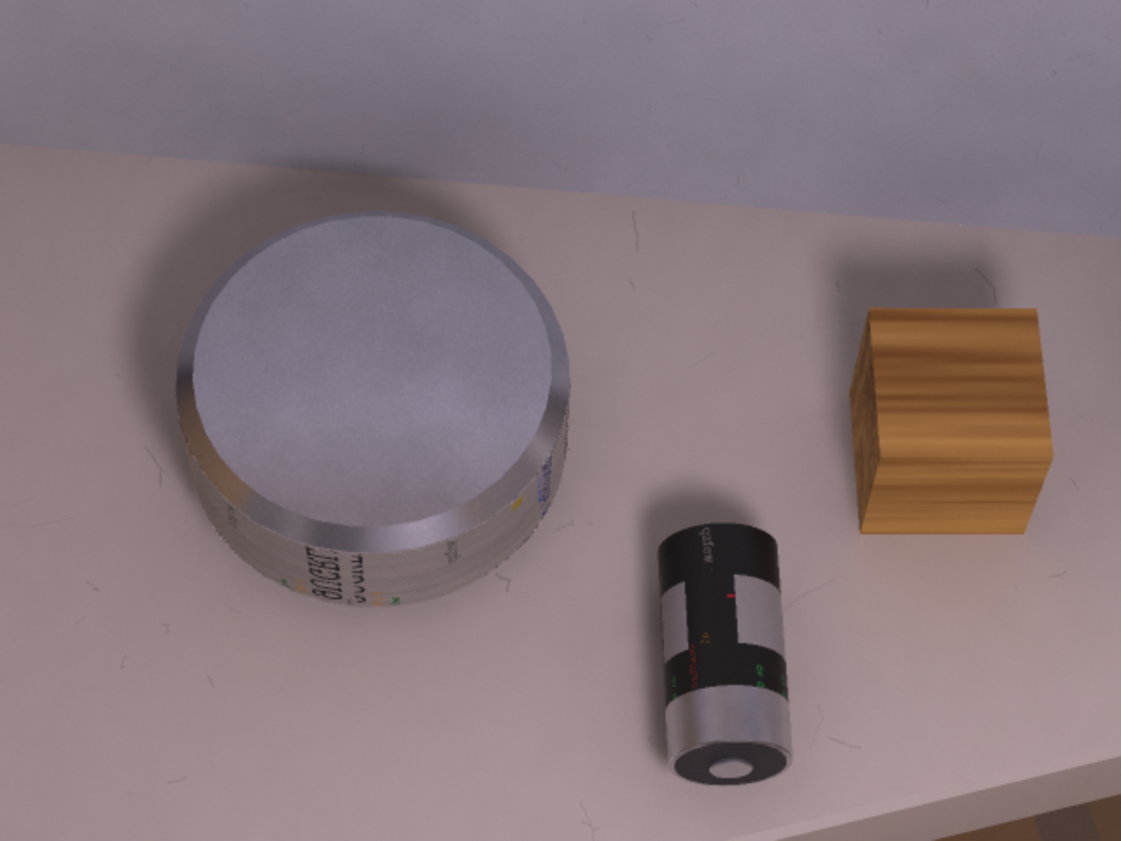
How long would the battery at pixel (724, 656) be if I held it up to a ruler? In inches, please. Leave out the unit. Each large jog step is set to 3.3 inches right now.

2.2

